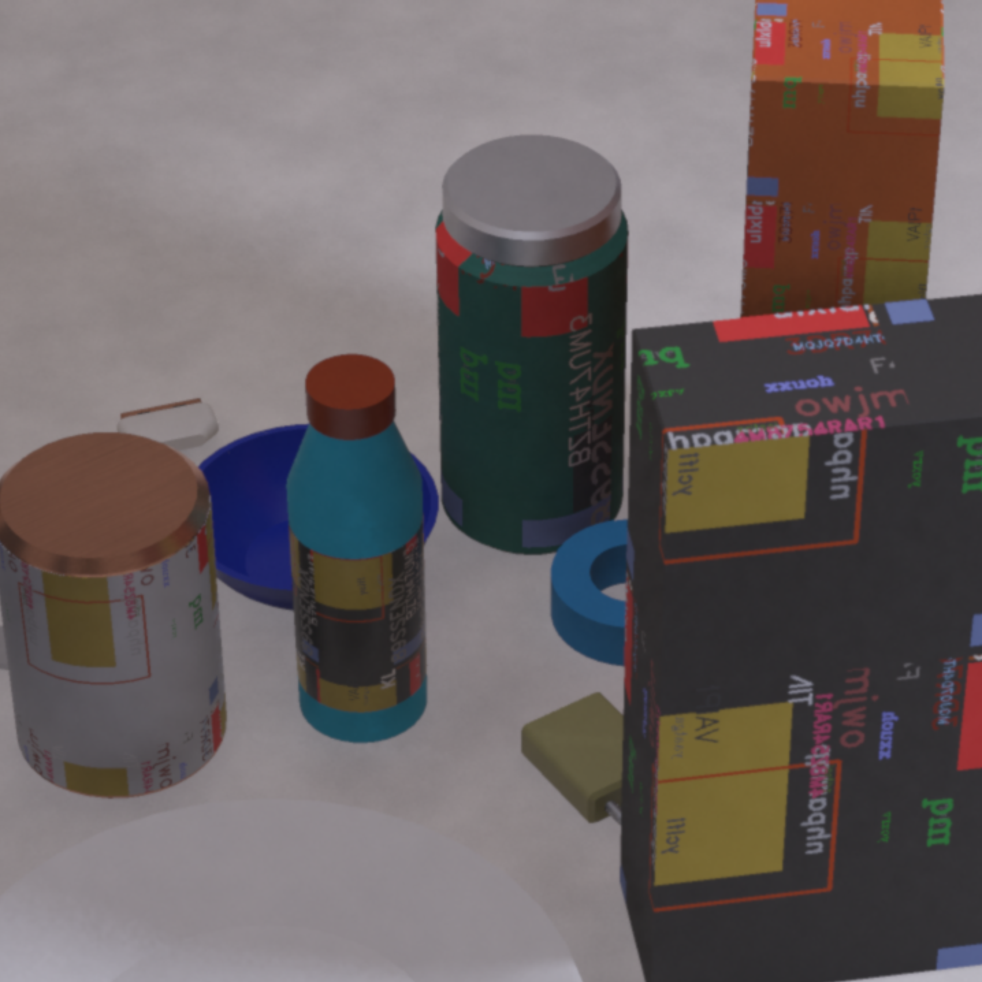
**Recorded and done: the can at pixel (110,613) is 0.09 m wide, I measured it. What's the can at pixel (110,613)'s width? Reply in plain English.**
From what you told me, 0.09 m.

